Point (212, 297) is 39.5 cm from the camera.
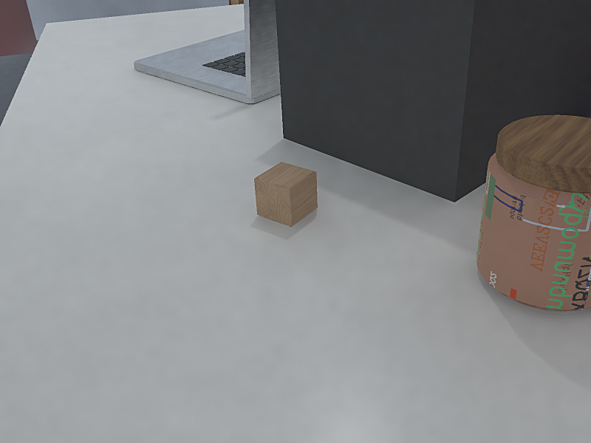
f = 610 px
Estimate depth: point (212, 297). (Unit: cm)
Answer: 39.5 centimetres
